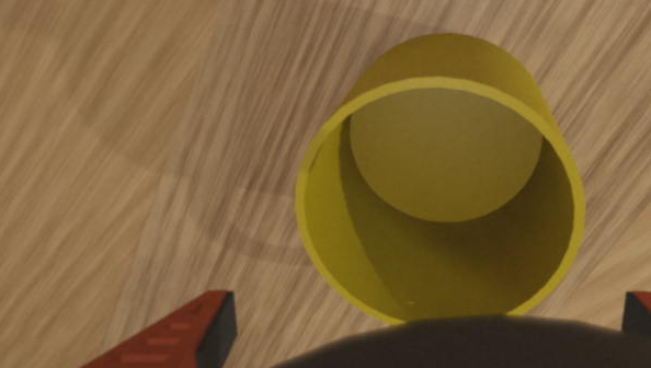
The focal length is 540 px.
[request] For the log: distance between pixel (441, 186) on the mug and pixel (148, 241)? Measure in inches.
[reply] 6.2 inches.
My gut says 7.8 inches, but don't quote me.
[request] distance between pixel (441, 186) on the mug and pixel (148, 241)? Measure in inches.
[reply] 6.2 inches.
